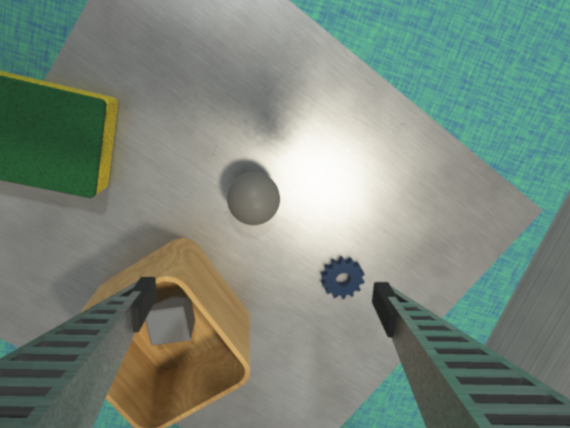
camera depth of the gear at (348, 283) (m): 0.336
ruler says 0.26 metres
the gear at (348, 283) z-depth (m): 0.26
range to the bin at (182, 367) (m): 0.269
